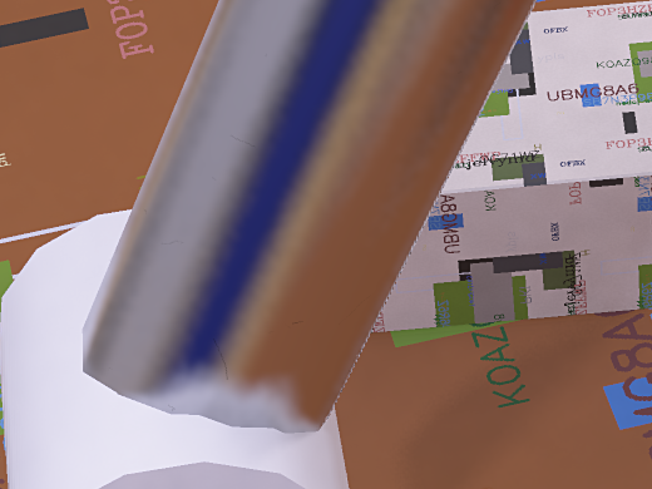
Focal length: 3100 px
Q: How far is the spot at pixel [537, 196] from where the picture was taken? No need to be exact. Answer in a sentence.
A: The spot at pixel [537, 196] is at a depth of 1.04 metres.
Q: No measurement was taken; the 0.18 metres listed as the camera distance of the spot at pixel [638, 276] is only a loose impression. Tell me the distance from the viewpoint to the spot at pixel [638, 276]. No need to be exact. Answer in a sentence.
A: The z-distance from the camera to the spot at pixel [638, 276] is 1.07 metres.
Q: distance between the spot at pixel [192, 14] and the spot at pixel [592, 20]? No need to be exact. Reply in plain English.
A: Straight-line distance, the spot at pixel [192, 14] to the spot at pixel [592, 20]: 0.19 metres.
